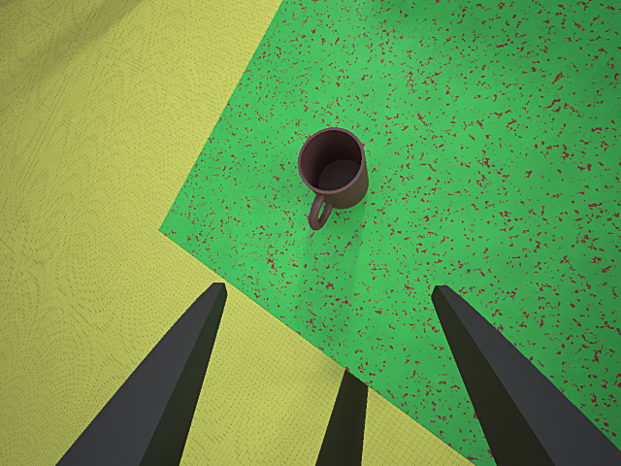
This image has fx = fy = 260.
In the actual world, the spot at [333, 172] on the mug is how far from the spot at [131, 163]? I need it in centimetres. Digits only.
148.6
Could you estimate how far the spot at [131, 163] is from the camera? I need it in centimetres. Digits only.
139.6
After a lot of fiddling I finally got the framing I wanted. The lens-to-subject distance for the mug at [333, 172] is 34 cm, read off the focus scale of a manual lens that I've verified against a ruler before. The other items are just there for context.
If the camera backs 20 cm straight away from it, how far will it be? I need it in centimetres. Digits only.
54
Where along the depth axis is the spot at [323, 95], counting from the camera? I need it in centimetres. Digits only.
35.8
